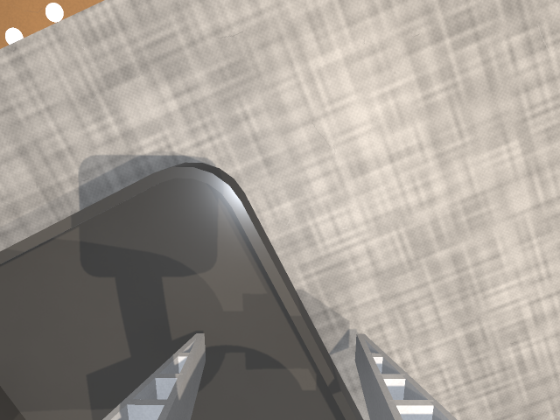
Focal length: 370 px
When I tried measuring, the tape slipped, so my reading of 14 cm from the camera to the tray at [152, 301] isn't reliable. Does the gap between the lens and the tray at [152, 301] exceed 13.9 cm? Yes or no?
yes
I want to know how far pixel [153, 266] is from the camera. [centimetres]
17.3 cm
